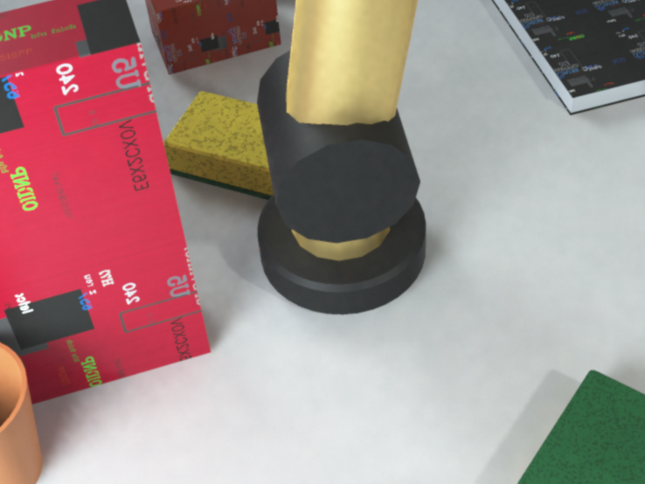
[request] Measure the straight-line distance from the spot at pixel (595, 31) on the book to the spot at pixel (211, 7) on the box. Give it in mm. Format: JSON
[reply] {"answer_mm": 347}
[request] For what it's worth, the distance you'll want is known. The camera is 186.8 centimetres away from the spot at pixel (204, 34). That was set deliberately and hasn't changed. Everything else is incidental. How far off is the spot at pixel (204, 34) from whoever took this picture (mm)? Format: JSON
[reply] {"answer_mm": 1868}
